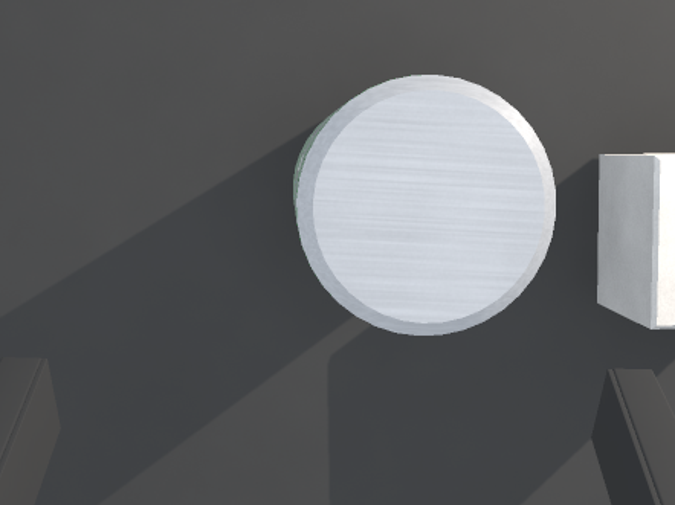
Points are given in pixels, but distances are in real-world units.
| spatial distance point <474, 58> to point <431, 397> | 0.13 meters. |
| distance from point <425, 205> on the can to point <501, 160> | 0.02 meters. |
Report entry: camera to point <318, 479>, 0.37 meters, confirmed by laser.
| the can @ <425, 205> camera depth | 0.24 meters. |
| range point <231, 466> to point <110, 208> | 0.11 meters. |
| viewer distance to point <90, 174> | 0.35 meters. |
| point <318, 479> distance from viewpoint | 0.37 meters. |
